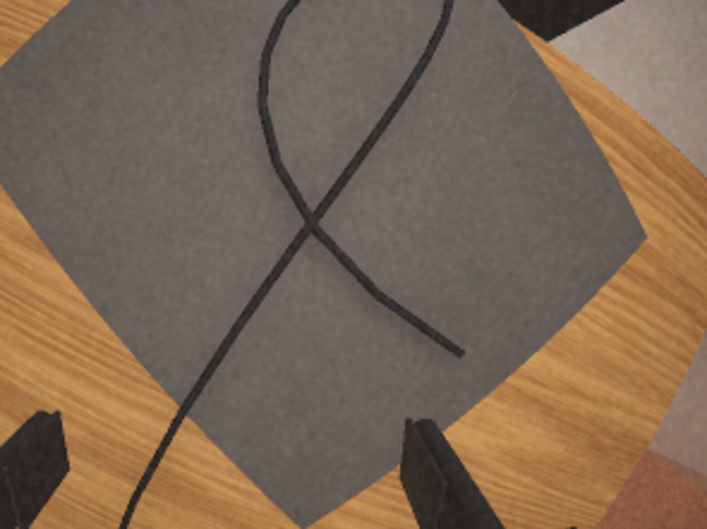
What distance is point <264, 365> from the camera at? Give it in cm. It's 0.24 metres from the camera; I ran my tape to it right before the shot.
24 cm

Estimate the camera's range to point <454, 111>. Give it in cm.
24 cm

